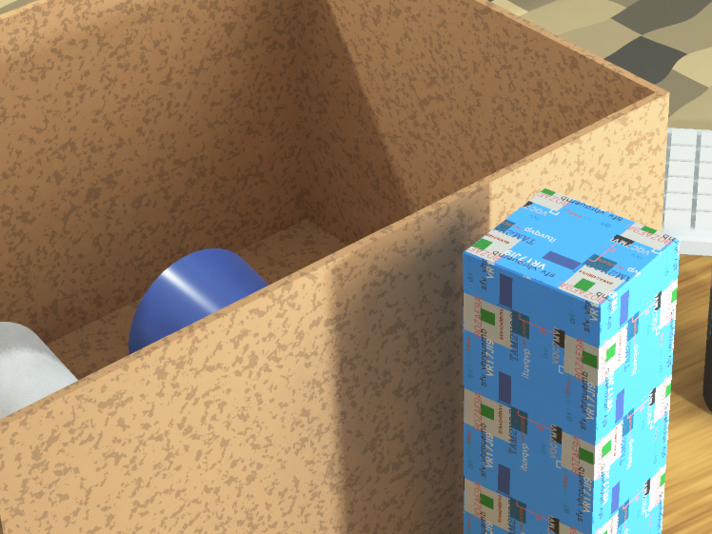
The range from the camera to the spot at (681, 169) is 144.5 centimeters.
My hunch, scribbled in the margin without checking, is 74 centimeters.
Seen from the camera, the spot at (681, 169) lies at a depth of 144.5 centimeters.
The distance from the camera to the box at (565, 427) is 102 centimeters.
